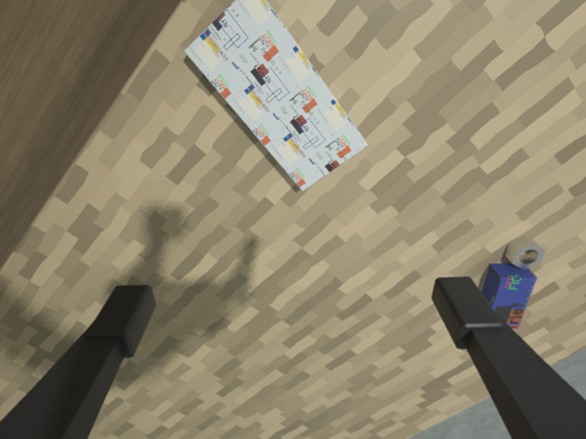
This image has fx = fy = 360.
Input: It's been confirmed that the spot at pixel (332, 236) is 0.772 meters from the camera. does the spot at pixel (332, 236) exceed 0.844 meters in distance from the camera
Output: No
